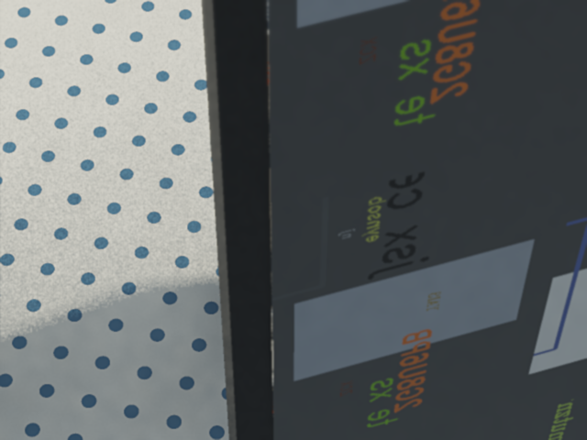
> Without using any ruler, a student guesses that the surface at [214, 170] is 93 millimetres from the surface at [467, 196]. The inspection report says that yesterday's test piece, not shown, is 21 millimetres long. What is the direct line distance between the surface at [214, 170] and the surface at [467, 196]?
I'd say 55 millimetres.
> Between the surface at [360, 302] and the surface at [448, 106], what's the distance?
Around 69 millimetres, point to point.
